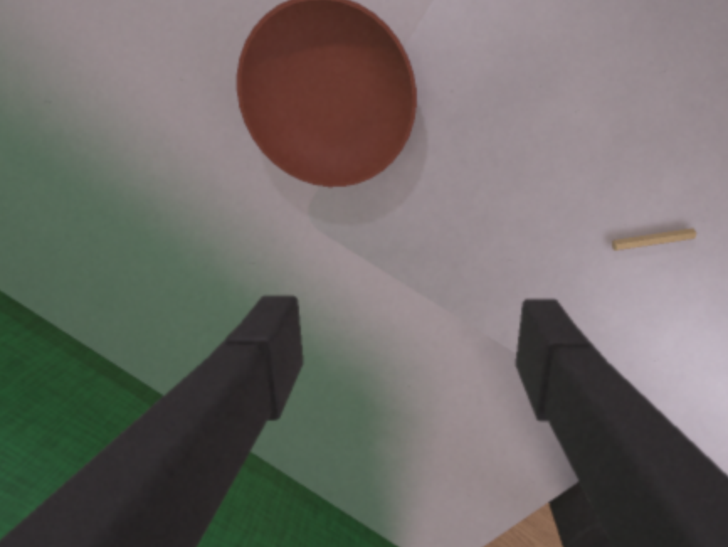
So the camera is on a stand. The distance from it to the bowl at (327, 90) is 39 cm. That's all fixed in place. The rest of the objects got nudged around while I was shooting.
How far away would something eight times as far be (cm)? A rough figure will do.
312 cm
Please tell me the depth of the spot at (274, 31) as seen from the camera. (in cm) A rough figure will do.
36 cm
